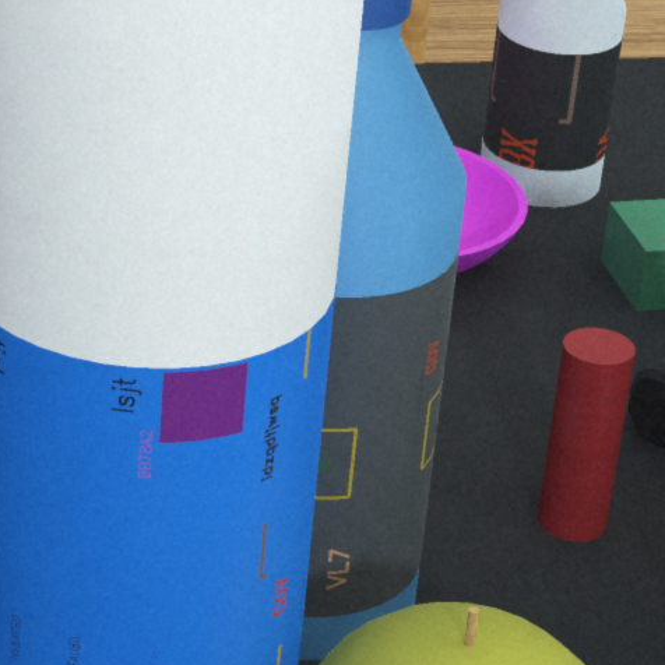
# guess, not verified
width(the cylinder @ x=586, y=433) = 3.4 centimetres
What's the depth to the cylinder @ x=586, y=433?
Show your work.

True size ≈ 2.0 cm
Edges: (550, 428), (619, 440)
Size in pixels = sqrt((619 - 550)^2 + (440 - 428)^2) = 70 px
Focal length ≈ 2660 px
Distance = focal length * true size / size in pixels = 2660 * 2.0 / 70 = 76.0 cm
